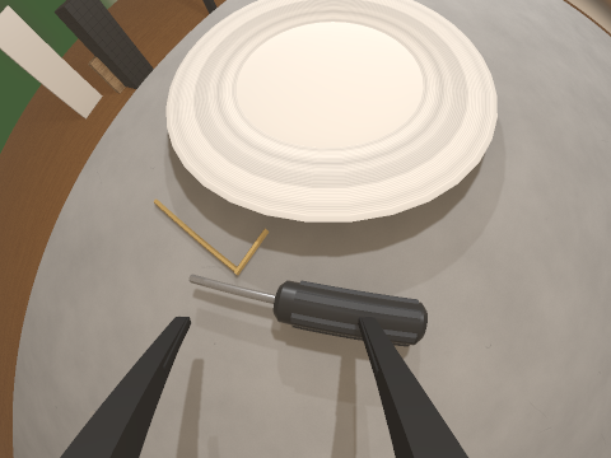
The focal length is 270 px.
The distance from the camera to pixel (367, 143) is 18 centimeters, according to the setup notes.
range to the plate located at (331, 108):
19.2 centimeters
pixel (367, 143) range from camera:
18 centimeters
